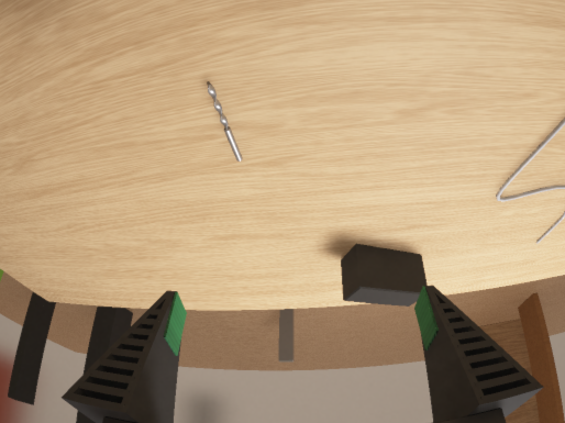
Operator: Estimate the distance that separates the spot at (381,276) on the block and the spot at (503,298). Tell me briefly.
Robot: Approximately 98.3 in.
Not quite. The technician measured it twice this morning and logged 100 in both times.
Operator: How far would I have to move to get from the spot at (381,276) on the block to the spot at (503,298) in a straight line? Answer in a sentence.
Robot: It's 100 in, as stated.
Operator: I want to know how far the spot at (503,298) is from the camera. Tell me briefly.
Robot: 86.7 in from the camera.
